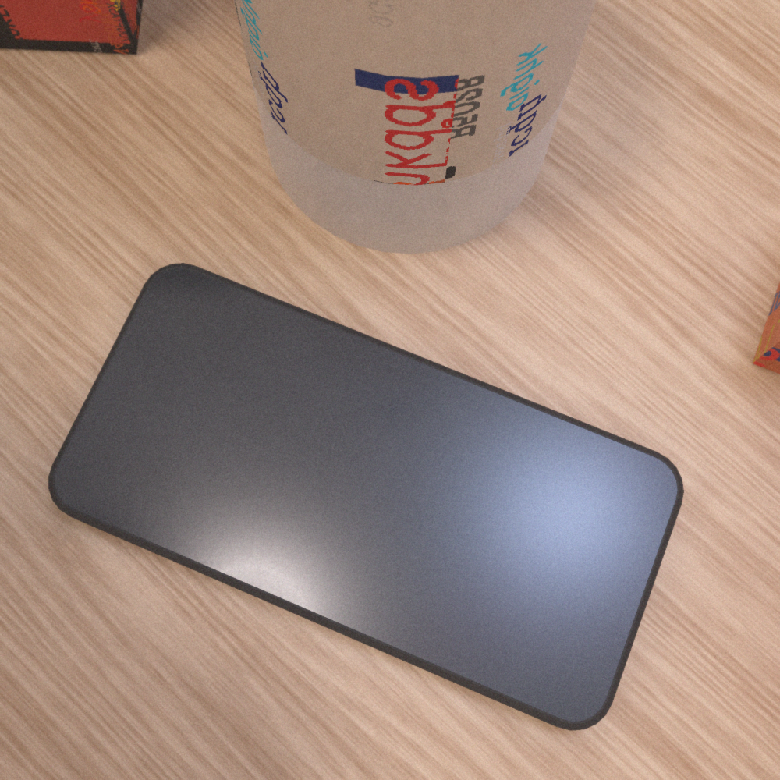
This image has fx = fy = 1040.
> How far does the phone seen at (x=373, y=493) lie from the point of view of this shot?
9.6 inches
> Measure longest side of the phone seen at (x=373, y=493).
5.5 inches
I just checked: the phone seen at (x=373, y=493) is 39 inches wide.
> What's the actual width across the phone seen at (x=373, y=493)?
Roughly 2.7 inches. The 39 inches figure must have the wrong number or unit.
